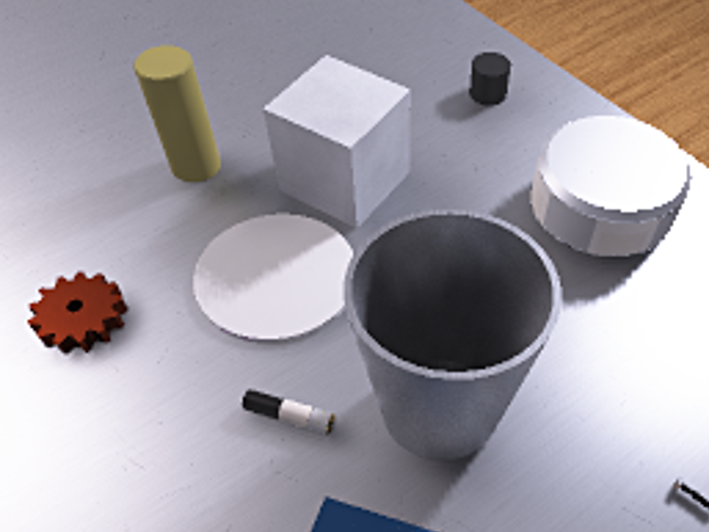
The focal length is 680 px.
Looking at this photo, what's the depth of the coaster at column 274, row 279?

37.9 centimetres

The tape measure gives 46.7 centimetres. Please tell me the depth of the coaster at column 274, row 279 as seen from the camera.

46.7 centimetres

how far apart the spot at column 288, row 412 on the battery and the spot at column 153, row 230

19.1 centimetres

